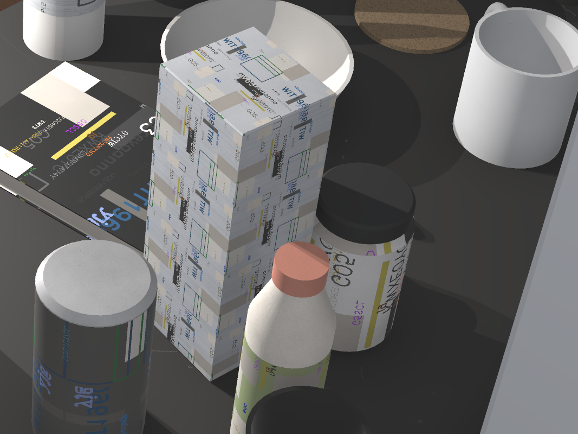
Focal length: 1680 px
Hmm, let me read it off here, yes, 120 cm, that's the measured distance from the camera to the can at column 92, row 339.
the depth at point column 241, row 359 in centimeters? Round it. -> 128 cm
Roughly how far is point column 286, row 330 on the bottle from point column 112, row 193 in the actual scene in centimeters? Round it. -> 33 cm
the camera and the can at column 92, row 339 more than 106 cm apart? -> Yep
